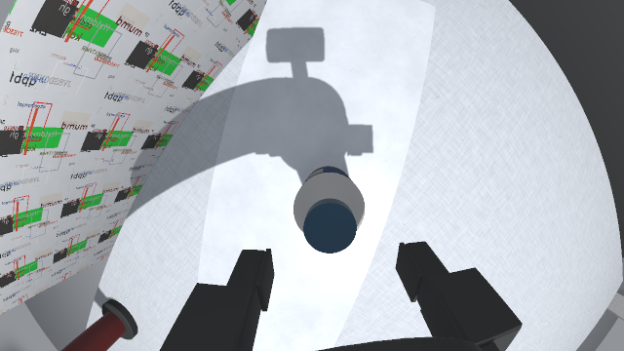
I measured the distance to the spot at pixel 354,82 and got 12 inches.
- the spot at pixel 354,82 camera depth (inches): 12
